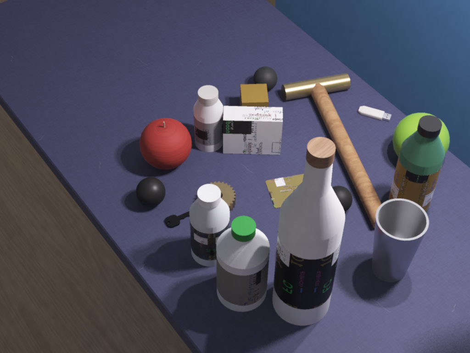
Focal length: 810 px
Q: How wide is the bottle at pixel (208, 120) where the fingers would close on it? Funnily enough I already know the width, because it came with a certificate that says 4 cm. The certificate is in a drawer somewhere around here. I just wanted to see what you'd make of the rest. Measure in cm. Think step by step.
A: Physical size ≈ 4.0 cm (from the question)
No estimate is needed, so the answer is 4.0 cm.
